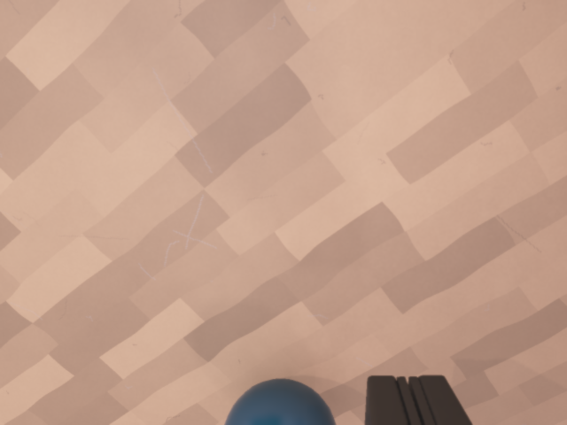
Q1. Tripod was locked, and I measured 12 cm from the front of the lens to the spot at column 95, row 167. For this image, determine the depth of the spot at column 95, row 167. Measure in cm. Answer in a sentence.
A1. No need to estimate: it's 12 cm.

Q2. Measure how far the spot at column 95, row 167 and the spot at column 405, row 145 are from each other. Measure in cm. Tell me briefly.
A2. 8.6 cm

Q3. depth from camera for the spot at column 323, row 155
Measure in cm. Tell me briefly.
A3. 11.6 cm.

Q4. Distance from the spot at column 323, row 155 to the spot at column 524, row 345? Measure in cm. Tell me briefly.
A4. 9.1 cm

